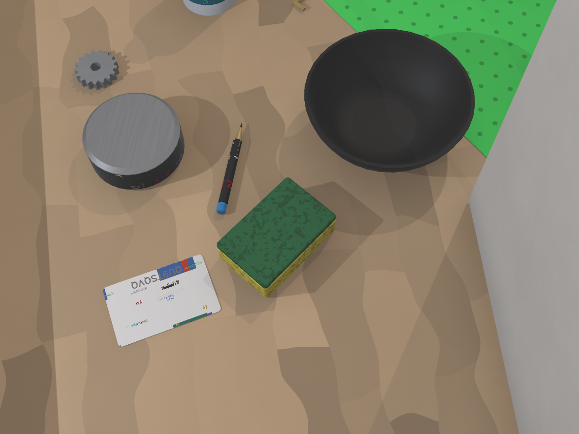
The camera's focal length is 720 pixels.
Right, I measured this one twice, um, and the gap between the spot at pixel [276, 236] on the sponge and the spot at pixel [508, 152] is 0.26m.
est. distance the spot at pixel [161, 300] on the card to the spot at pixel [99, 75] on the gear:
0.319m
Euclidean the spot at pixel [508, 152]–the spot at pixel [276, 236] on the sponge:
0.26m
